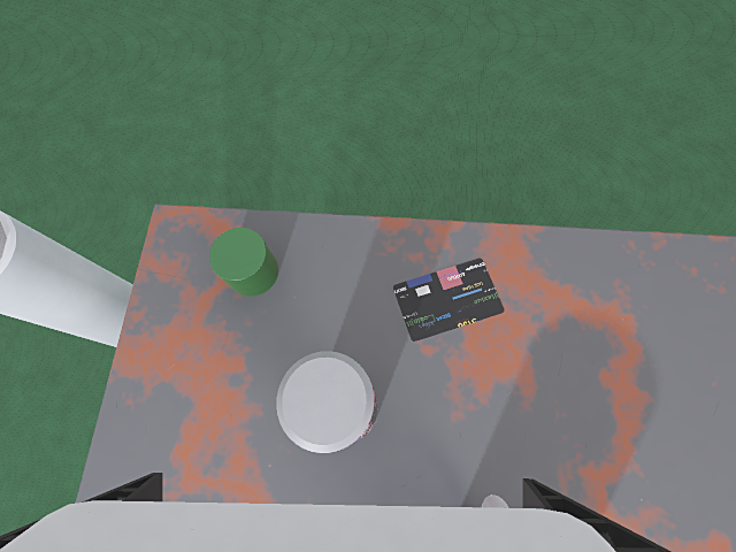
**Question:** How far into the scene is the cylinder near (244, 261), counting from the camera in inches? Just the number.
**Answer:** 13.9

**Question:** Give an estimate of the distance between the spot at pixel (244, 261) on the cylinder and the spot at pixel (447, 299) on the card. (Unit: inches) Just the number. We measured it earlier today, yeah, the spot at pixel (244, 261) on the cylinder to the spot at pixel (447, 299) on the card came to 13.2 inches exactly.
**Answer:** 13.2

